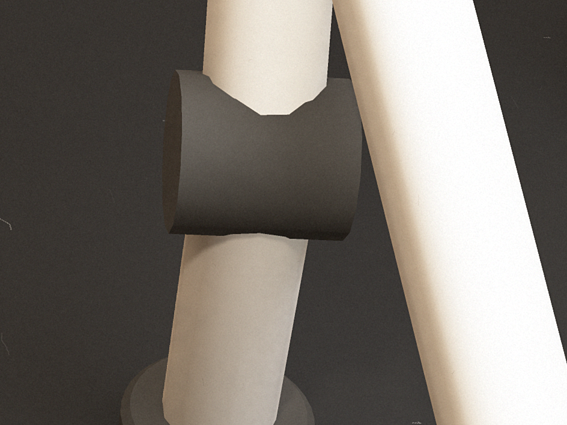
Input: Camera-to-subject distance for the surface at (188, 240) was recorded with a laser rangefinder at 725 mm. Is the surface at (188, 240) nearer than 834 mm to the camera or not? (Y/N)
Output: Y
